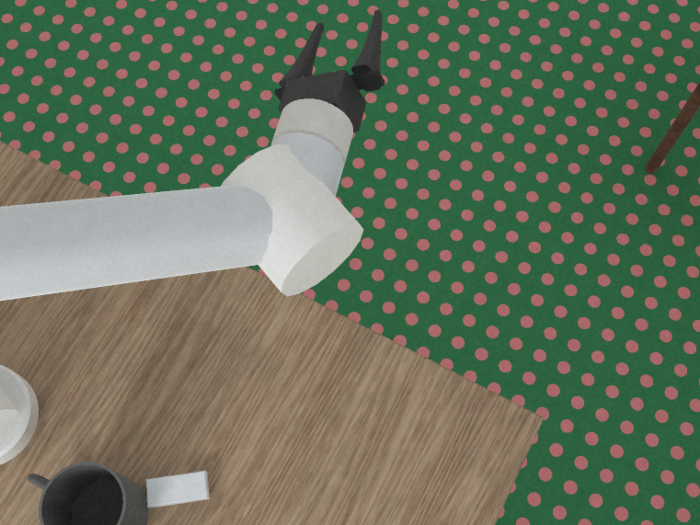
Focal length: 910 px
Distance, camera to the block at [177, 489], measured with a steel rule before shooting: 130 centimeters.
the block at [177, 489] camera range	130 centimeters
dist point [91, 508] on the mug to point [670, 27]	242 centimeters
